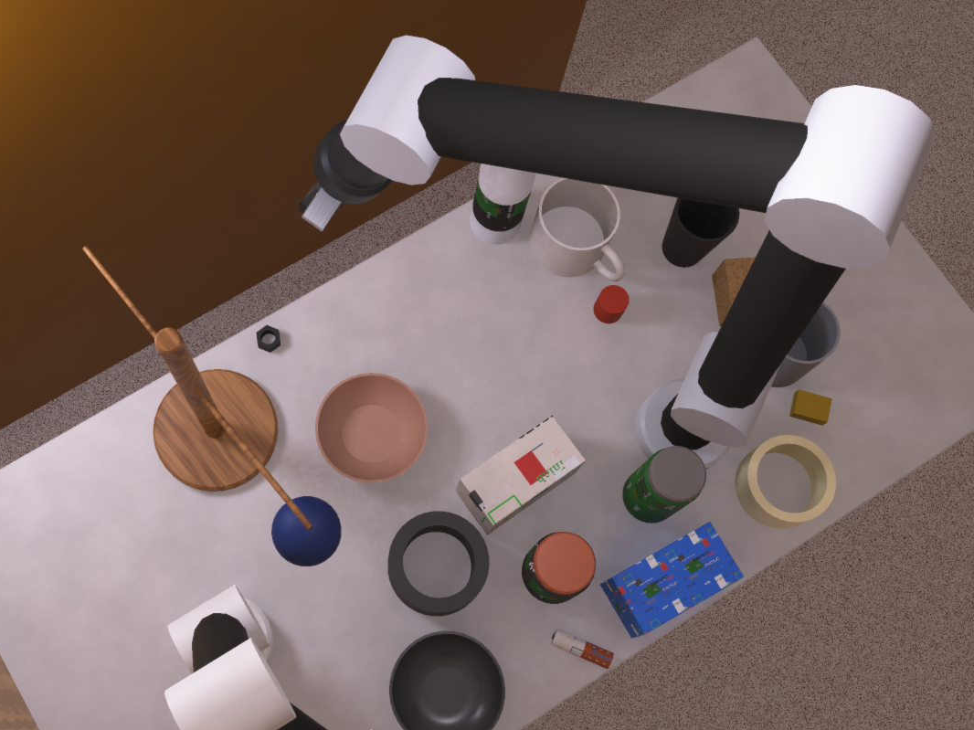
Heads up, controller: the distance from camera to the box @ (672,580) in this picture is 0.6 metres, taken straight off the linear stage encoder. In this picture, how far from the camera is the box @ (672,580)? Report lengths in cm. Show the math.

Distance from the camera ≈ 60.0 cm, as given
So the depth is 60.0 cm.
